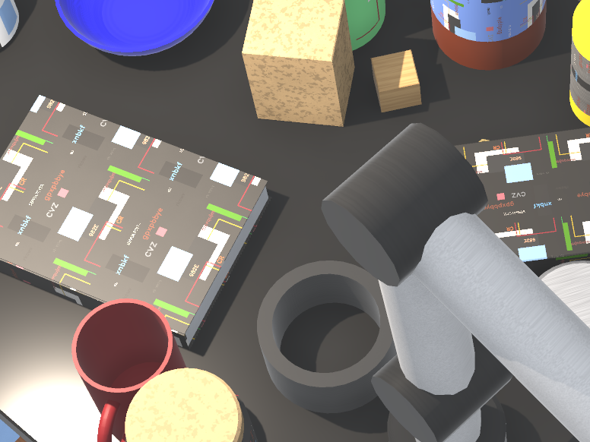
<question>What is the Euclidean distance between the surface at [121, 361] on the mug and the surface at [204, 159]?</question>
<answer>0.17 m</answer>
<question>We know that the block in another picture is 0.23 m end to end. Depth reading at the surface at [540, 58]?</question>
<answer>1.446 m</answer>
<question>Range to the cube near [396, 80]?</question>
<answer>1.414 m</answer>
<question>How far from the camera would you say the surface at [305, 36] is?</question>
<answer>1.365 m</answer>
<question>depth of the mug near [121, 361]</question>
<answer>1.342 m</answer>
